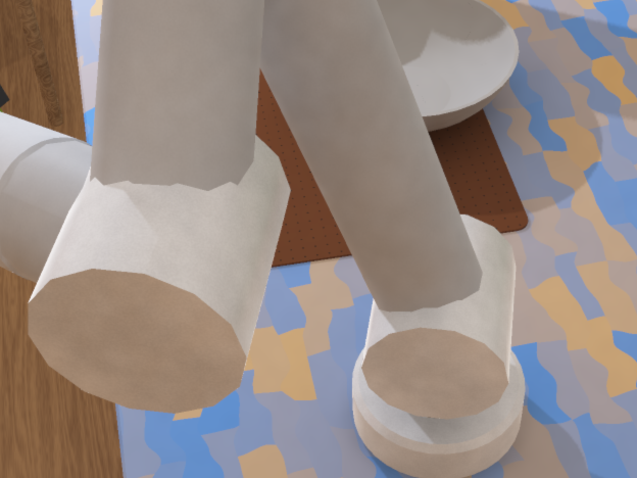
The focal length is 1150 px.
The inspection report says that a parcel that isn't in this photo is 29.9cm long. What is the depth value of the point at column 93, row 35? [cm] About 100.5cm.
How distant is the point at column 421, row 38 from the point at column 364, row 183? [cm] About 44.1cm.
